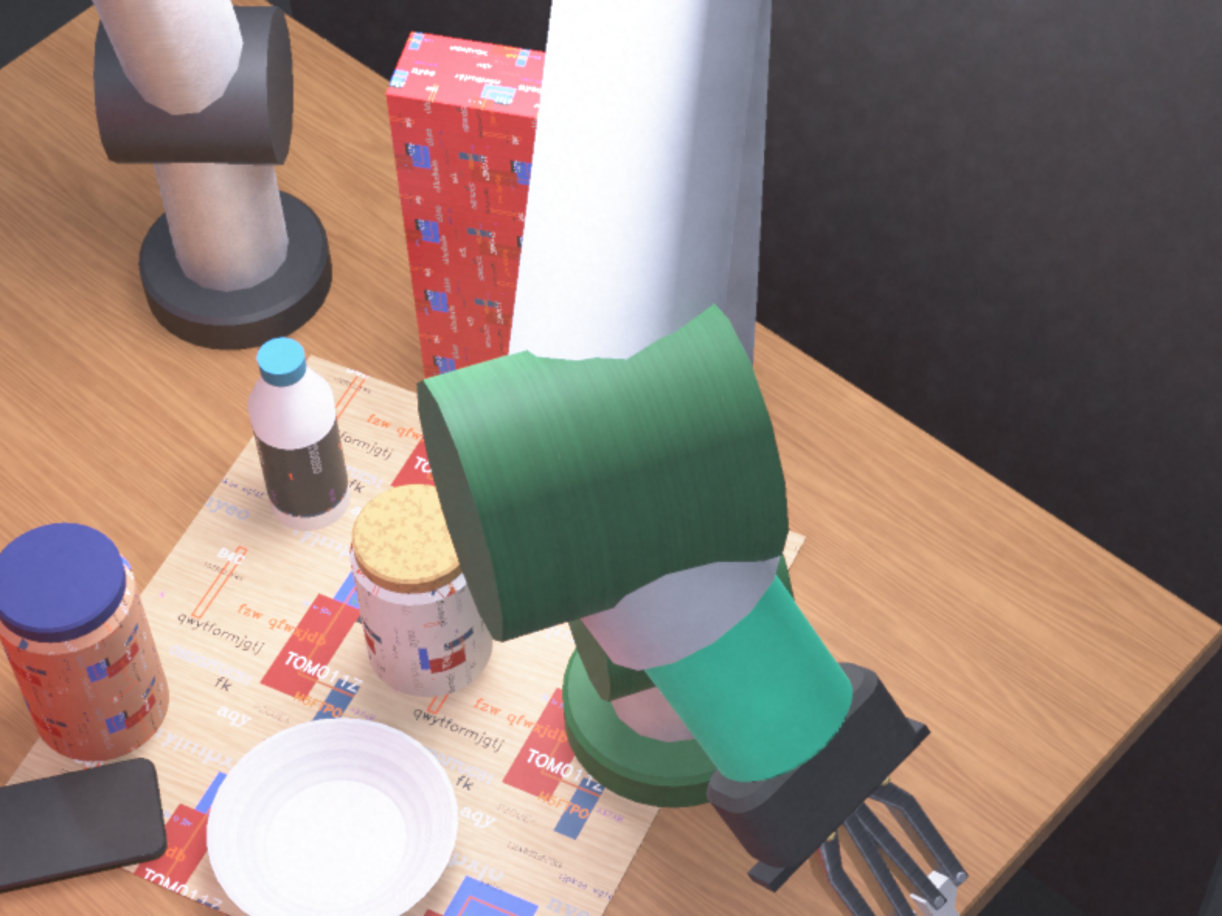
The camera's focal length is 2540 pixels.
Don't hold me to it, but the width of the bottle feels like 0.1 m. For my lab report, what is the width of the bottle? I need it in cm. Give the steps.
Depth ≈ 165.2 cm
Opposite edges: (257, 443), (337, 425)
Size in the image = √((337 − 257)² + (443 − 425)²) = 82 px
True size = depth × size in the image ÷ focal length = 165.2 × 82 ÷ 2540 = 5.3 cm
